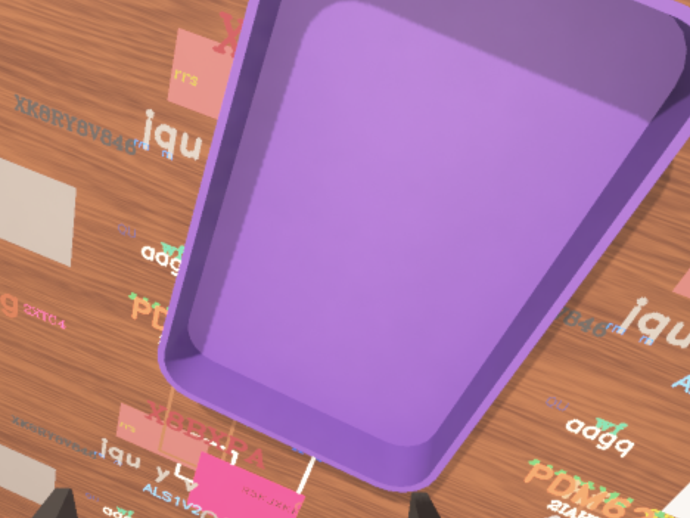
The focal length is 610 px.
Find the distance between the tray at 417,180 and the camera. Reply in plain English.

Its depth is about 0.237m.

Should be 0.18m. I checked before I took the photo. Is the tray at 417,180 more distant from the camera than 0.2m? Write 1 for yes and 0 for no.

0

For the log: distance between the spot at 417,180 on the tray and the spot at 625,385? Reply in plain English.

0.095m

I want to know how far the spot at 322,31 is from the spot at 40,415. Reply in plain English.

Straight line: 0.219m.

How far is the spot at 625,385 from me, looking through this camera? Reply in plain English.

0.2m.

